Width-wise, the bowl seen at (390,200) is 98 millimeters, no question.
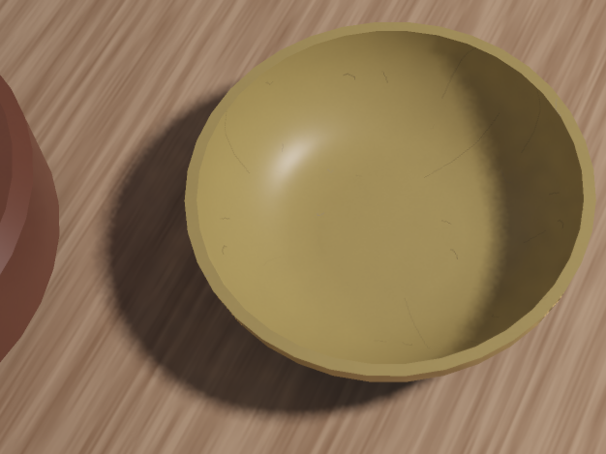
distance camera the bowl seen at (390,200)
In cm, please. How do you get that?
Physical span ≈ 9.8 cm (your figure)
Edge pixels: (185, 201), (595, 201)
Span in the image = 595 − 185 = 410 px
Focal length ≈ 1270 px
Depth = focal length × physical span / span in the image = 1270 × 9.8 / 410 = 30.4 cm
